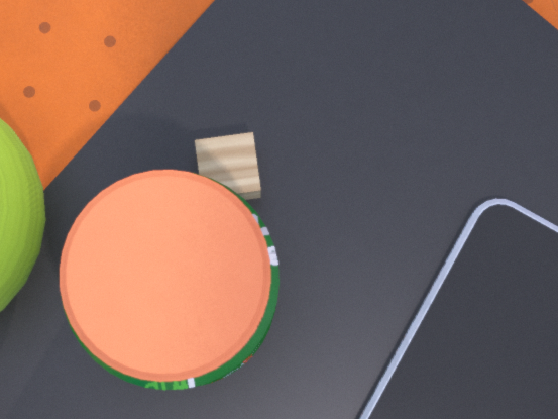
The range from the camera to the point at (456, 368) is 448 mm.
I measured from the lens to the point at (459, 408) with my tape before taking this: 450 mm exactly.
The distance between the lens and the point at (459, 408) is 450 mm.
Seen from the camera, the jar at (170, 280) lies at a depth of 362 mm.
